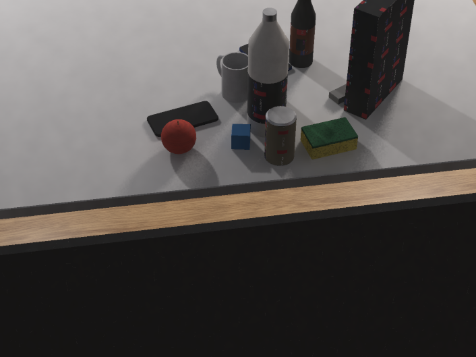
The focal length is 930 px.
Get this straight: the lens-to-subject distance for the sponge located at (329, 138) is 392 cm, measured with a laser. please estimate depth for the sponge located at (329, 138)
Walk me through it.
Depth = 392.0 cm (as stated)
So the depth is 392.0 cm.
